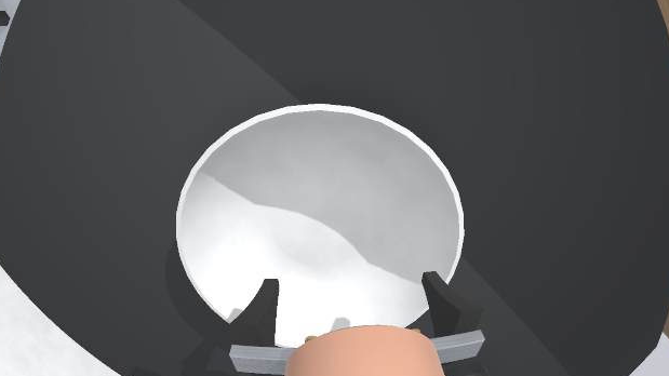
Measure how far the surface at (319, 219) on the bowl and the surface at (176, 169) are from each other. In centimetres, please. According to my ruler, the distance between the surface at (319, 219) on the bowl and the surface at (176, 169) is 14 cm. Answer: 14 cm
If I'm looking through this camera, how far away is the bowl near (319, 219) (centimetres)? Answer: 25.4 cm
